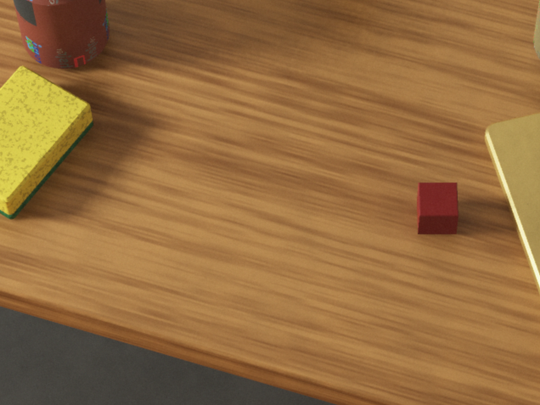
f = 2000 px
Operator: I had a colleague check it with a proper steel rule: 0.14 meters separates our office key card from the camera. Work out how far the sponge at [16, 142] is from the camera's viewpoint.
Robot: 1.4 meters
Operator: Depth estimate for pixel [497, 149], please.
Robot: 1.4 meters
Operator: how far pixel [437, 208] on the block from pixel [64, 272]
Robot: 0.3 meters
